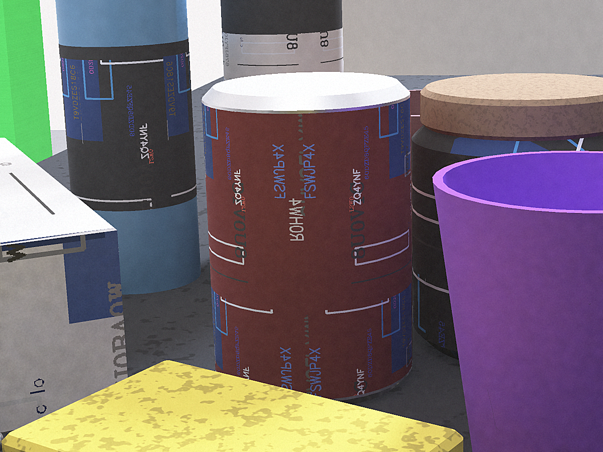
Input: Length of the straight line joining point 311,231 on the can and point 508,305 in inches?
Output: 3.6 inches
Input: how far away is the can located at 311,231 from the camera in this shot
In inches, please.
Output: 15.4 inches
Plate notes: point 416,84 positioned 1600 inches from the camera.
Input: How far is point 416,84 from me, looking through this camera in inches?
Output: About 48.6 inches, going by the photo. Is 1600 inches a typo?
